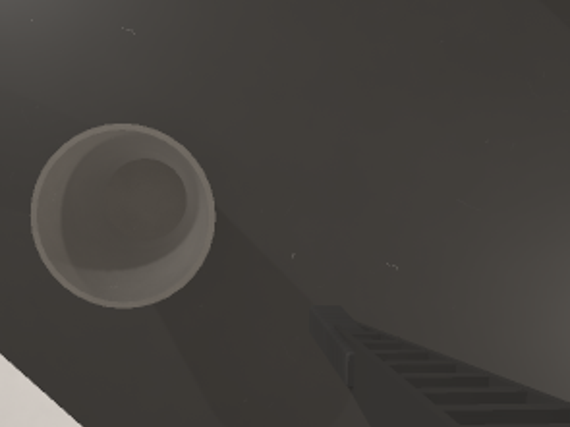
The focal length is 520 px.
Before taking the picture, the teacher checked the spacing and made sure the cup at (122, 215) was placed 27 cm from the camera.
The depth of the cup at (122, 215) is 27 cm.
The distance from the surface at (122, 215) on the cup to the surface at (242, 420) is 13 cm.
